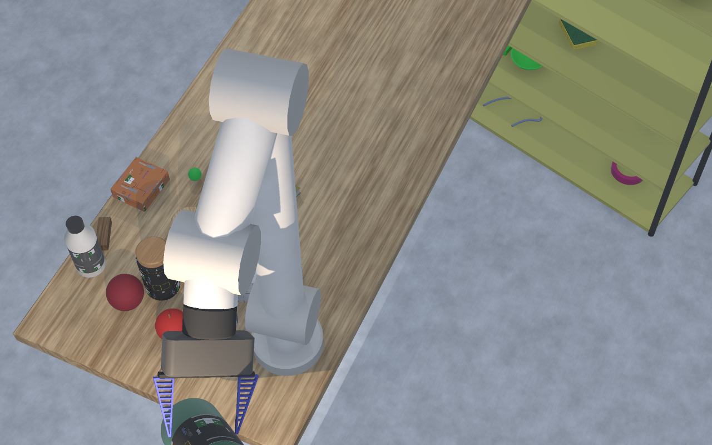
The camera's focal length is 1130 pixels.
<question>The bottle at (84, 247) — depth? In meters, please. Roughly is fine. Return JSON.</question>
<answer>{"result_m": 2}</answer>
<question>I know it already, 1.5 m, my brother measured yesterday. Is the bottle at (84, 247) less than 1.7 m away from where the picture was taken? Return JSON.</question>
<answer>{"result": true}</answer>
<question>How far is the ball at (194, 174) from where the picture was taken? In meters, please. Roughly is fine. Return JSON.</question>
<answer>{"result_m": 1.6}</answer>
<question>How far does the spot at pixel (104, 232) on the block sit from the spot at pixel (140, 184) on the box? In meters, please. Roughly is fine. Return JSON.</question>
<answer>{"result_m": 0.1}</answer>
